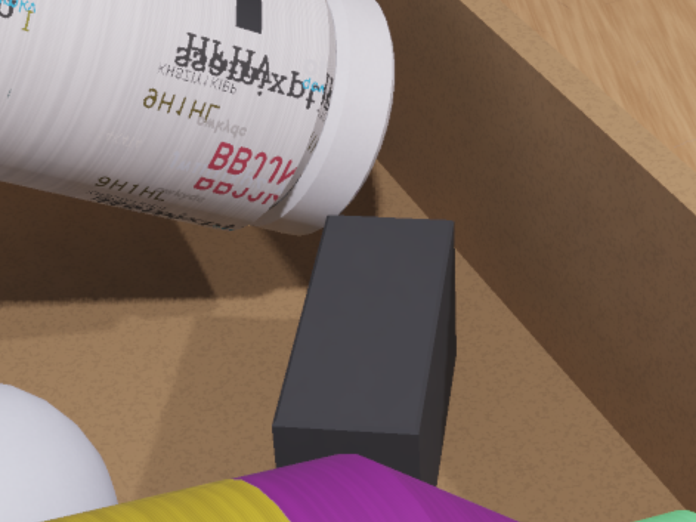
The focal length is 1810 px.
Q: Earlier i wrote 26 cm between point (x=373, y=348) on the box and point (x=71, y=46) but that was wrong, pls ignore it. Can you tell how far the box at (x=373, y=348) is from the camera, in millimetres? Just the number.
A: 360
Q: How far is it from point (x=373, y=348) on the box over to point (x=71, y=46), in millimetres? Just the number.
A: 83
